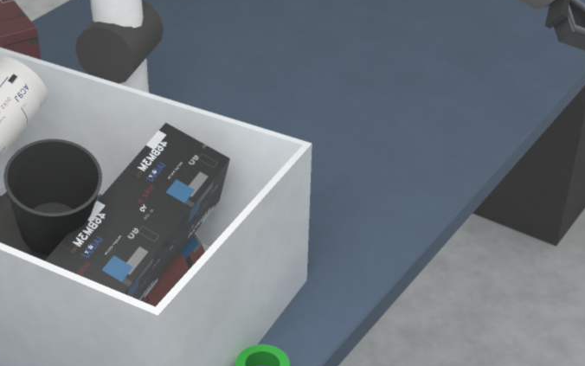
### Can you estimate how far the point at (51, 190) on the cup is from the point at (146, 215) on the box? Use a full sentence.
A string stretched from the point at (146, 215) on the box to the point at (51, 190) on the cup would measure 3.8 inches.

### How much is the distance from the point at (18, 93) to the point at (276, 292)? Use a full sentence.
The segment joining the point at (18, 93) and the point at (276, 292) has a length of 12.4 inches.

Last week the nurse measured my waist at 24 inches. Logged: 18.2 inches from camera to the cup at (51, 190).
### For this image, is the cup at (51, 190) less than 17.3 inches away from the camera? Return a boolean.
false

